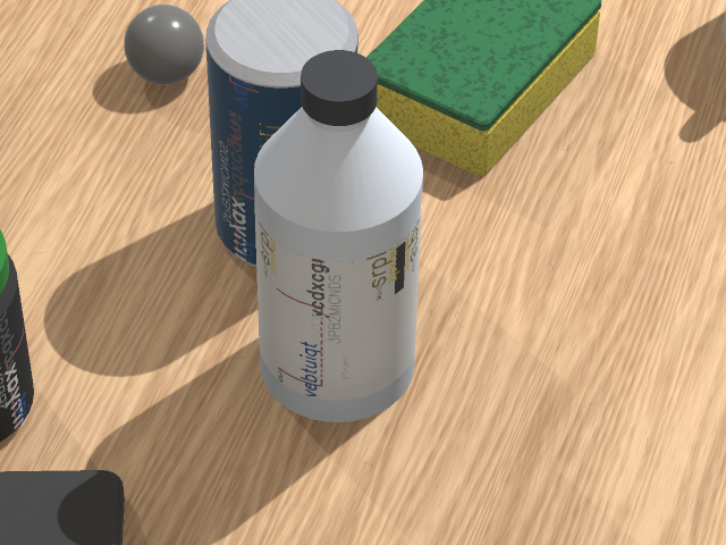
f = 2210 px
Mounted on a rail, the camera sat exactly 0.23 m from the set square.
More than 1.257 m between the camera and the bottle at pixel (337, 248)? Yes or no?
No.
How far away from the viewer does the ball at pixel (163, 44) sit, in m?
1.078 m.
